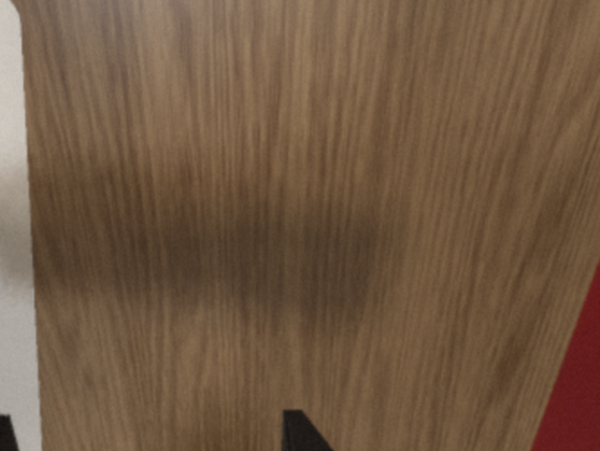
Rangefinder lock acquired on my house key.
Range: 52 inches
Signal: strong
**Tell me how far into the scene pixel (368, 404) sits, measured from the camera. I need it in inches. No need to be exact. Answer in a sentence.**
The depth at pixel (368, 404) is 10 inches.

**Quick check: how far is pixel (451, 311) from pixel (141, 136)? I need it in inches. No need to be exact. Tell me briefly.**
Straight-line distance, pixel (451, 311) to pixel (141, 136): 5 inches.

